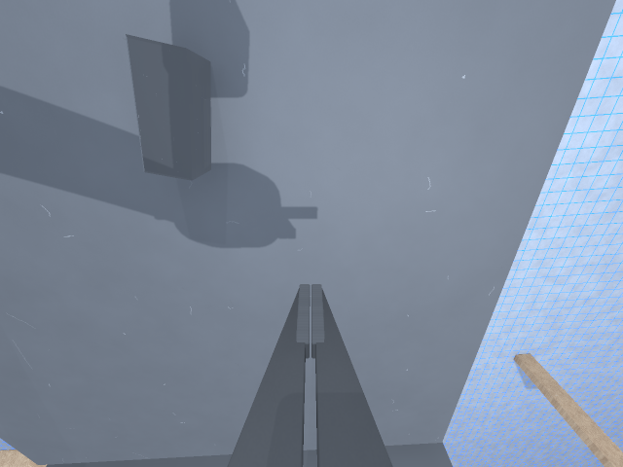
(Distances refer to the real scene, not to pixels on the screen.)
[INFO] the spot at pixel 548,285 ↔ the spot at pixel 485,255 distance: 49 inches
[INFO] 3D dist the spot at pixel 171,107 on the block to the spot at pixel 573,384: 91 inches
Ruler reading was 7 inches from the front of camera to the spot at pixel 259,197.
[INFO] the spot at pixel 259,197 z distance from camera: 7 inches
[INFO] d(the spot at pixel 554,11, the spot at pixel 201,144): 9 inches
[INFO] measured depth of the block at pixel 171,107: 5 inches
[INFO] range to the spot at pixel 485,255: 8 inches
